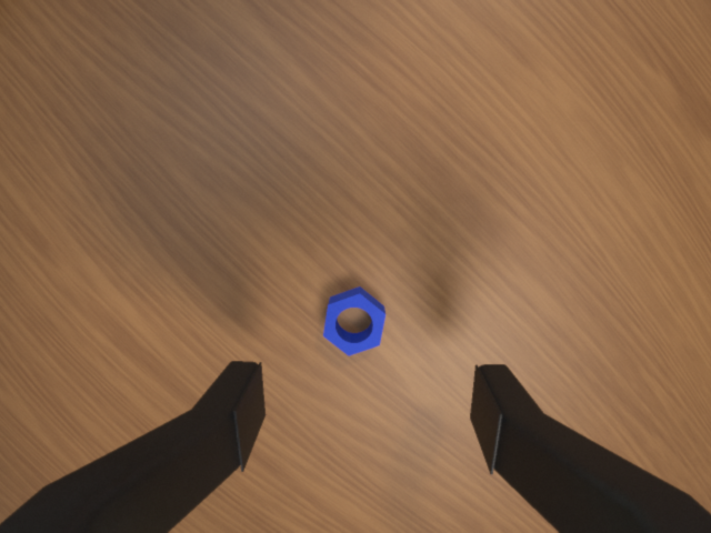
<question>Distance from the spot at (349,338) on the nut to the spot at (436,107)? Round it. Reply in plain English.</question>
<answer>I'd say 8 centimeters.</answer>
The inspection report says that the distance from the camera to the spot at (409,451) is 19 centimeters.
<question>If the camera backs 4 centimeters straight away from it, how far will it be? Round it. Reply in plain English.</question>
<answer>It works out to 23 centimeters.</answer>
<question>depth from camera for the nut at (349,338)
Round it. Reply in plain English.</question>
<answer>17 centimeters from the camera.</answer>
